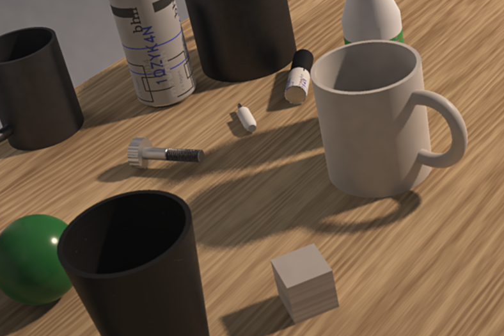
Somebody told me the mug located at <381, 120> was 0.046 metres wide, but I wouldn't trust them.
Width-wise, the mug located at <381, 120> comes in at 0.09 metres.
